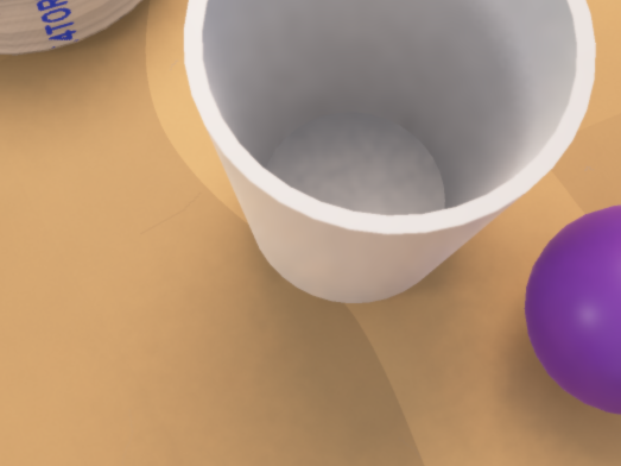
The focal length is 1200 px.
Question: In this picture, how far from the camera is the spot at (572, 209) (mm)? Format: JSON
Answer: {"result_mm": 278}

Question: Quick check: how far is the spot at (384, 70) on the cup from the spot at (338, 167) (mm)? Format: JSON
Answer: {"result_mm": 26}

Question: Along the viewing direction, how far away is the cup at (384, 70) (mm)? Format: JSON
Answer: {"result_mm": 262}

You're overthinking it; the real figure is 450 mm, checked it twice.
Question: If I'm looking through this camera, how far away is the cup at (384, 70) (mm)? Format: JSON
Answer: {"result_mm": 450}

